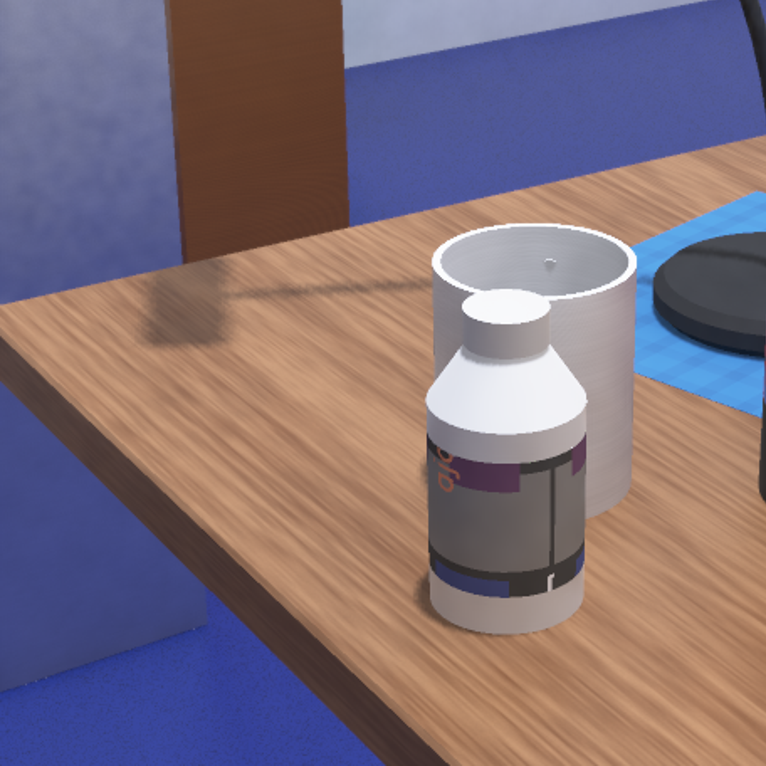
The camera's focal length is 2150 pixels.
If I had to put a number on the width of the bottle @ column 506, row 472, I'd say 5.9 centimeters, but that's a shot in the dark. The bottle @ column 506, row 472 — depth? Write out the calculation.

Physical size ≈ 5.5 cm
Edge pixels: (427, 461), (585, 461)
Size in pixels = 585 - 427 = 158 px
Depth = focal length × physical size / size in pixels = 2150 × 5.5 / 158 = 74.8 cm
